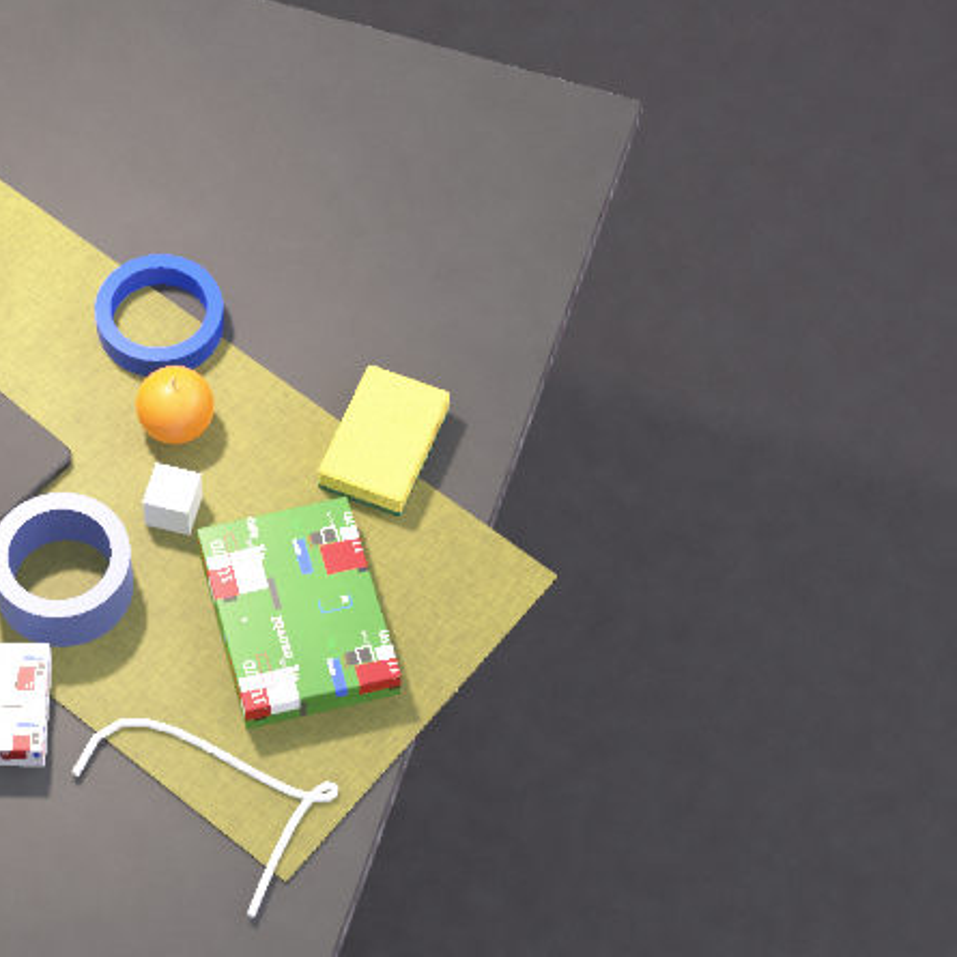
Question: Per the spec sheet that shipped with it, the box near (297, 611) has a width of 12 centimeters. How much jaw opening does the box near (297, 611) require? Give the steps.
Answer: Real size = 12.0 cm, as given
There's nothing to calculate: the width is 12.0 cm.
